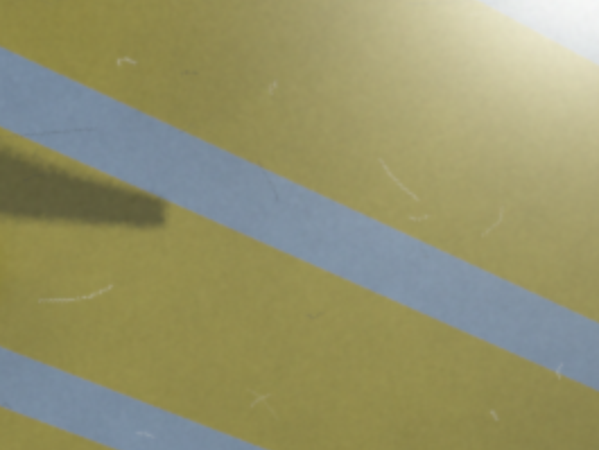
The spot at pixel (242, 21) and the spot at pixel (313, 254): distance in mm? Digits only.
47
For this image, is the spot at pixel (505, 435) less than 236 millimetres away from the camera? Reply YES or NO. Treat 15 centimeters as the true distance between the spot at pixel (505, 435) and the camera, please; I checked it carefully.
YES
